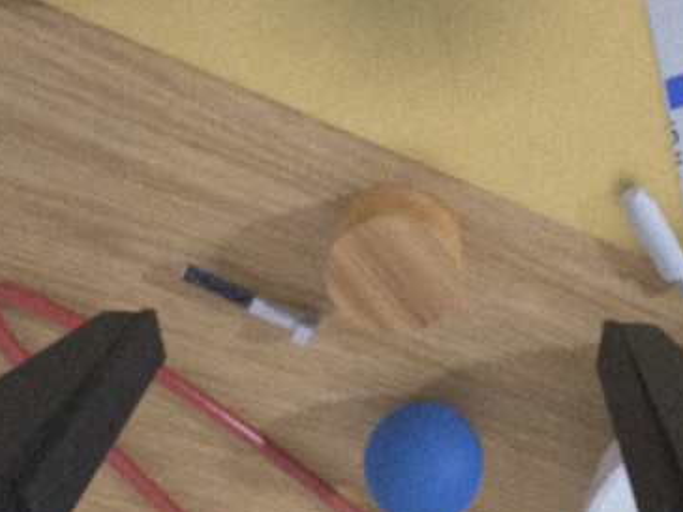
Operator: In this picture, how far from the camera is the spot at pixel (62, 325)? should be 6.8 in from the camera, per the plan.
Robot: 9.5 in.
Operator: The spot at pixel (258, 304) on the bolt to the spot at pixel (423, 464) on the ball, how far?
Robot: 3 in.
